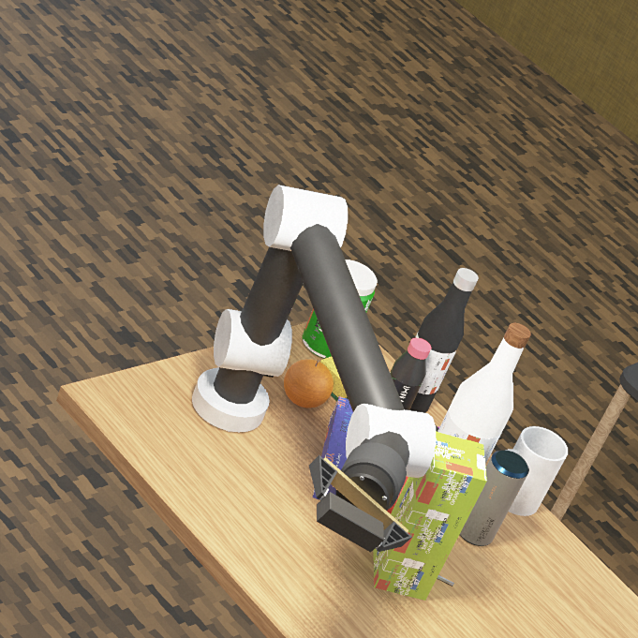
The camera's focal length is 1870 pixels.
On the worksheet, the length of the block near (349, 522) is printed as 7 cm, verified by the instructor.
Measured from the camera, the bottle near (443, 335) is 221 cm away.
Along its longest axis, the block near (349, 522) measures 7 cm.
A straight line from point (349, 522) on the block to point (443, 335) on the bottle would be 54 cm long.
